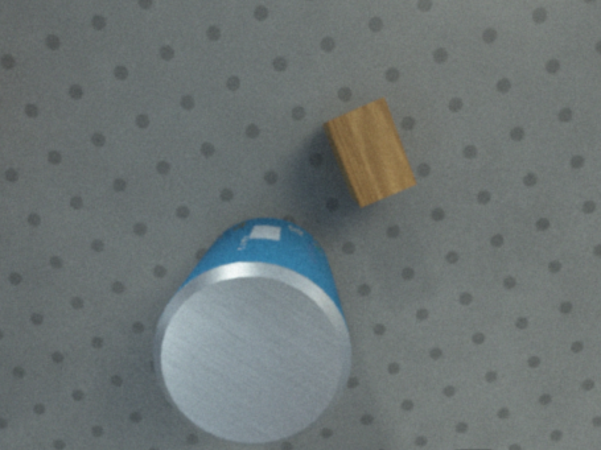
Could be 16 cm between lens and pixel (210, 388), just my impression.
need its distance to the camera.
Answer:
Pixel (210, 388) sits about 18.6 cm away.
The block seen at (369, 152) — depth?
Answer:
23.9 cm.
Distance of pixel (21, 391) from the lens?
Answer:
Estimated at 30.2 cm.
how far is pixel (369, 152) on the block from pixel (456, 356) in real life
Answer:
Just about 14.2 cm.
